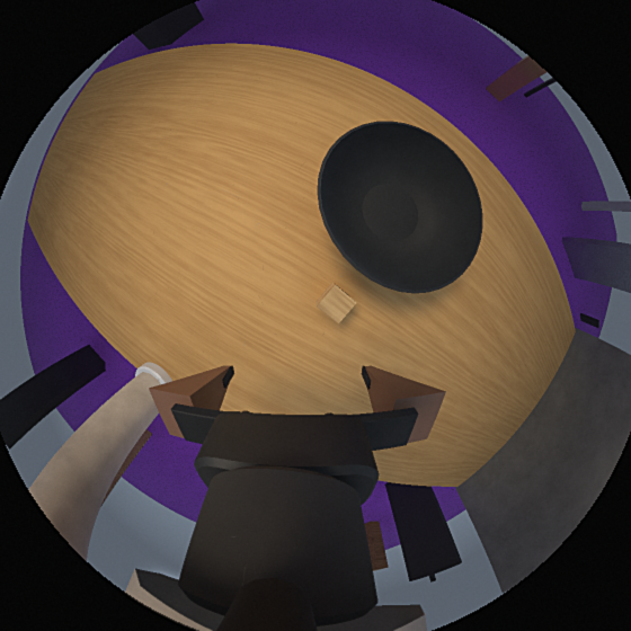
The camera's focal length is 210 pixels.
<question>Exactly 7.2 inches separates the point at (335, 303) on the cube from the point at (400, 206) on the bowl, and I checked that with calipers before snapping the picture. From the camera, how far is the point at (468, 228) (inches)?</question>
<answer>Approximately 8.8 inches.</answer>
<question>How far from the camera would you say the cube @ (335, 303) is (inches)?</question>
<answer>Approximately 10.9 inches.</answer>
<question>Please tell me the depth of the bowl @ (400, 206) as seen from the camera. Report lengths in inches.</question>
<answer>Approximately 10.7 inches.</answer>
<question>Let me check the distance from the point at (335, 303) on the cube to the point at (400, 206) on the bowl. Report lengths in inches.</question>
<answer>7.2 inches.</answer>
